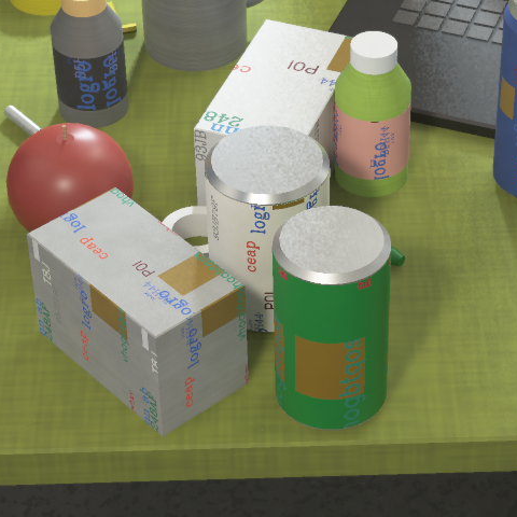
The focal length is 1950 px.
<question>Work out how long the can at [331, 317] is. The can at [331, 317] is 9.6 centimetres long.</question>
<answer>9.6 centimetres</answer>
